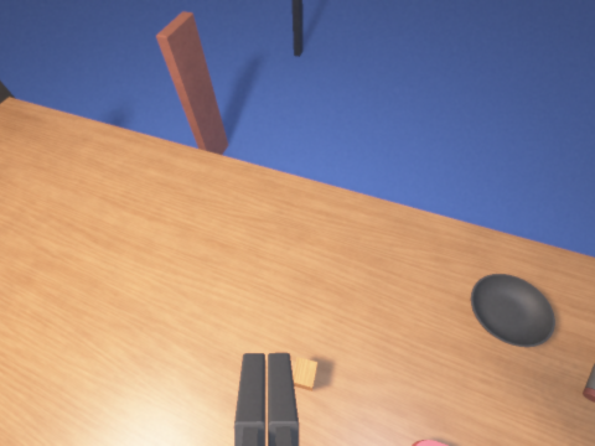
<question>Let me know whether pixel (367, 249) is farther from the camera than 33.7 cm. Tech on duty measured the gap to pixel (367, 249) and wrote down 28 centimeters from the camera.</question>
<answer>No</answer>
